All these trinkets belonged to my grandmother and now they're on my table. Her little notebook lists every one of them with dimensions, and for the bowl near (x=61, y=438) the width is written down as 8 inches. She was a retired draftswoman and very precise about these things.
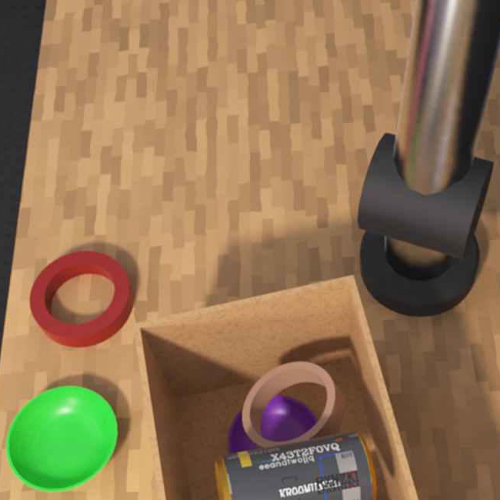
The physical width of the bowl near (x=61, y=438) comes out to 8 inches.
